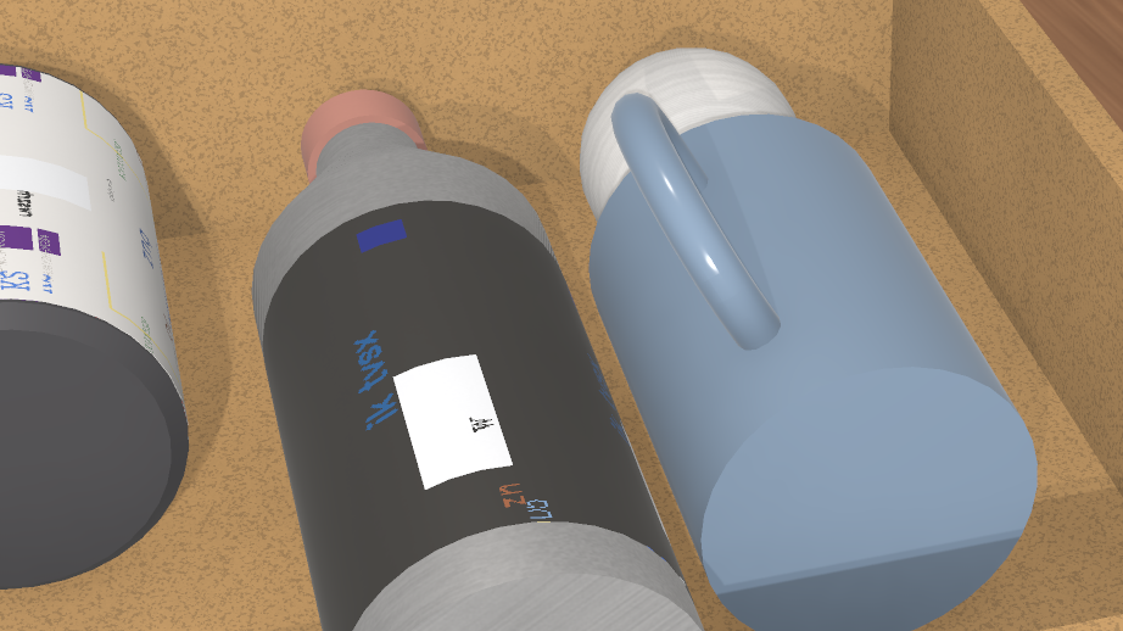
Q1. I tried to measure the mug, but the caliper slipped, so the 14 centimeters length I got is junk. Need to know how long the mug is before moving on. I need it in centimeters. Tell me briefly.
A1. around 12.2 centimeters

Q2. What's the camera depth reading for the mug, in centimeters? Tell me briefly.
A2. Its depth is about 48.3 centimeters.

